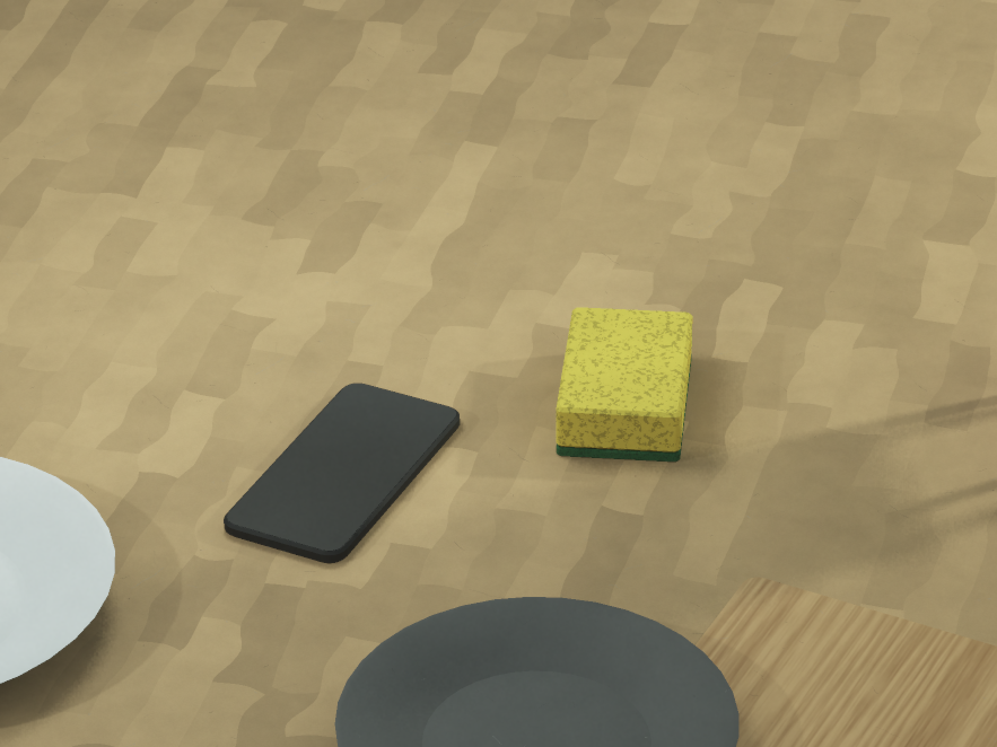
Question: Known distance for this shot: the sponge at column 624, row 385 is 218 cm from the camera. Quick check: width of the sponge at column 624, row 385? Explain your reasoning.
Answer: Distance from the camera: about 218.0 cm (given)
Opposite edges: (561, 381), (687, 387)
Size in the image = sqrt((687 - 561)^2 + (387 - 381)^2) = 126 px
Focal length: about 3660 px
True size = distance from the camera * size in the image / focal length = 218.0 * 126 / 3660 = 7.5 cm
